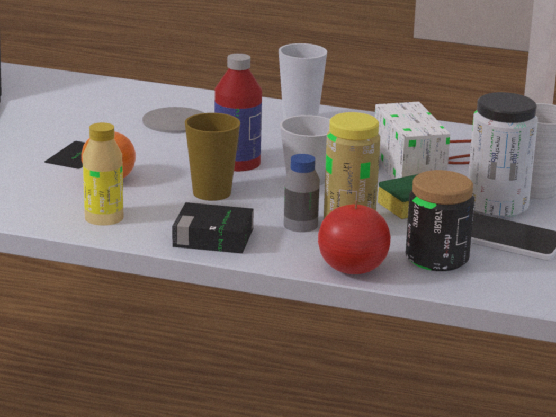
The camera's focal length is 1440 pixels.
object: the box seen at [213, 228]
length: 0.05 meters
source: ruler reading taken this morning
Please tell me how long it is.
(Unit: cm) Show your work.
True size = 5.0 cm (your figure)
So the length is 5.0 cm.
